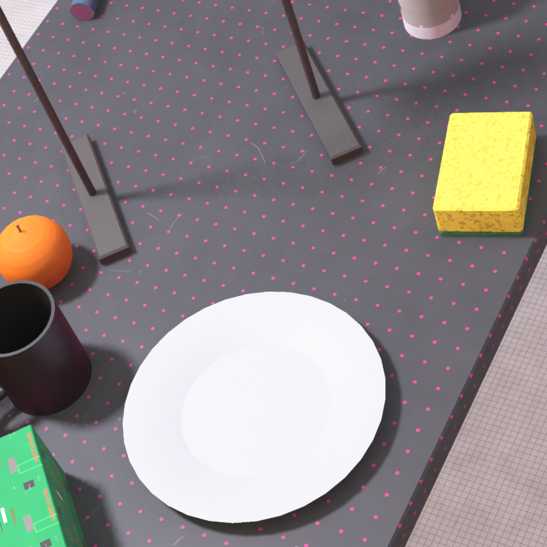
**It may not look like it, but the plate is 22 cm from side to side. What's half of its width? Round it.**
Going by the figure you gave, it's 11 cm.

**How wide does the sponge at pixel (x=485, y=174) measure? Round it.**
8 cm wide.

